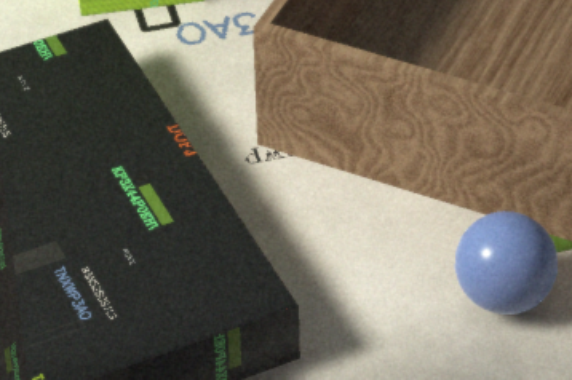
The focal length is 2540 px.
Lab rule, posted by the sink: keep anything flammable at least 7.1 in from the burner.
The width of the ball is 1.5 in.
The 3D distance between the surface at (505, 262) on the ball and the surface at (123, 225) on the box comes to 5.9 in.
